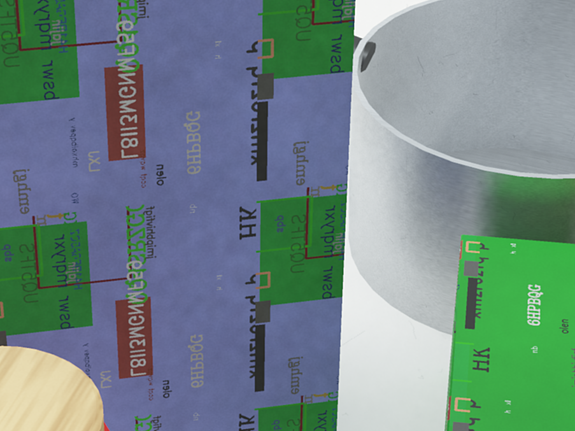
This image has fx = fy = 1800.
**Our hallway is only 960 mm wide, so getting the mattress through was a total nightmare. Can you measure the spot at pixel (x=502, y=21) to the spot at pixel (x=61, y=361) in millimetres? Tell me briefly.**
Close to 400 mm.

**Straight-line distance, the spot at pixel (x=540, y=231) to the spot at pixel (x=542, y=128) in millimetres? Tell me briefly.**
Estimated: 170 mm.

